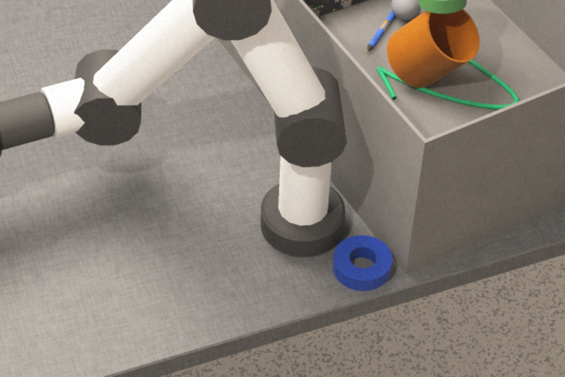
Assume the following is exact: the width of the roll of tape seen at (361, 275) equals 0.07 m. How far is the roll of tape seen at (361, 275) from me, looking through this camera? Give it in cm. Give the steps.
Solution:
Actual size = 7.0 cm (as stated)
Edges: (333, 263), (391, 263)
Apparent size = 391 - 333 = 58 px
Focal length ≈ 1310 px
Distance from the camera = focal length · actual size / apparent size = 1310 · 7.0 / 58 = 158.1 cm
